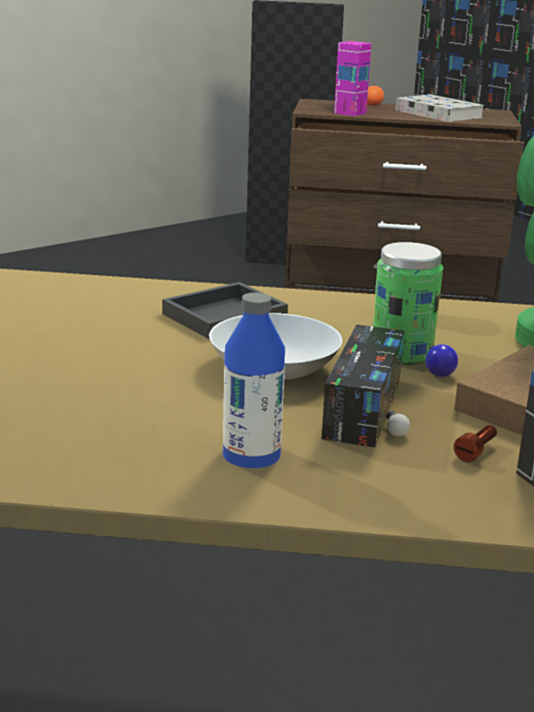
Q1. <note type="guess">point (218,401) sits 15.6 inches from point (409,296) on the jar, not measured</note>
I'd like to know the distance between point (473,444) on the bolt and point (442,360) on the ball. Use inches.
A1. Around 8.7 inches

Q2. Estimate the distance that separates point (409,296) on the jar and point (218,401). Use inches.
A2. Around 11.5 inches

